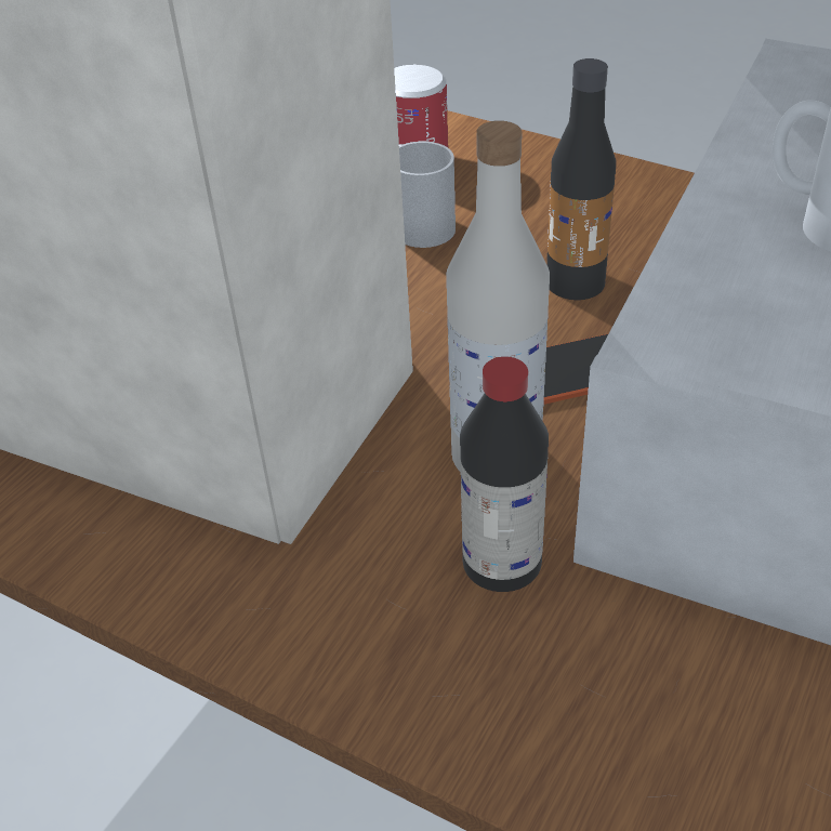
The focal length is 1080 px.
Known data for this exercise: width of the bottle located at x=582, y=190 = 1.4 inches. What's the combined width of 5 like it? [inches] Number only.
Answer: 7
